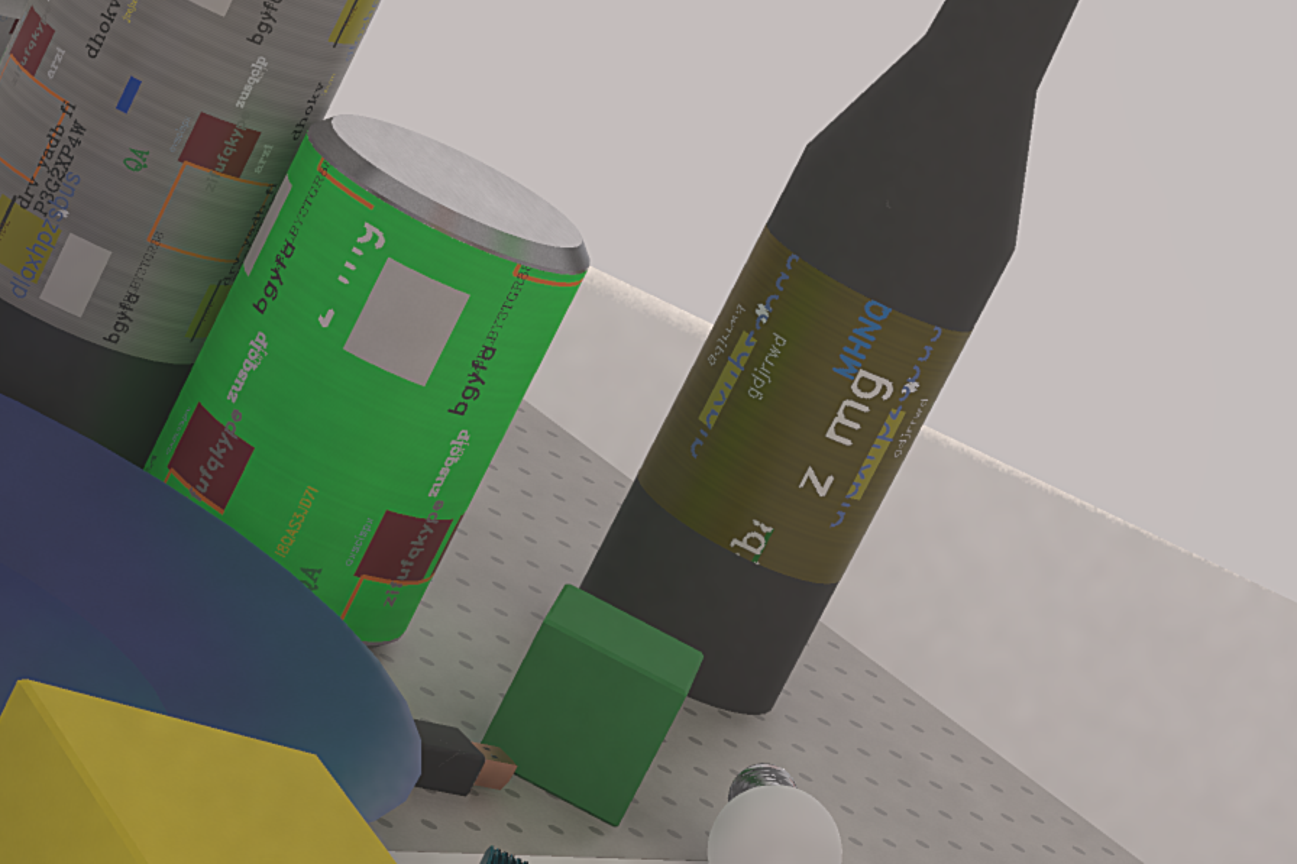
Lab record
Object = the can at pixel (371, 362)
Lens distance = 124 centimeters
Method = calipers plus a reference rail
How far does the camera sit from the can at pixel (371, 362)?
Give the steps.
Depth ≈ 124.0 cm (given)
Answer: 124.0 cm
